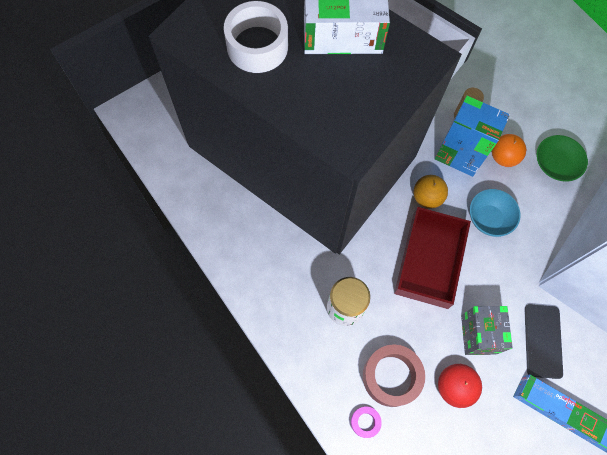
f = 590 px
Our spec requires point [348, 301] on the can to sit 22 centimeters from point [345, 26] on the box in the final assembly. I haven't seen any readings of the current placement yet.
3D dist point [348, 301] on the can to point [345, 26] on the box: 47.5 centimeters.
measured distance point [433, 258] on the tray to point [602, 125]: 51.1 centimeters.
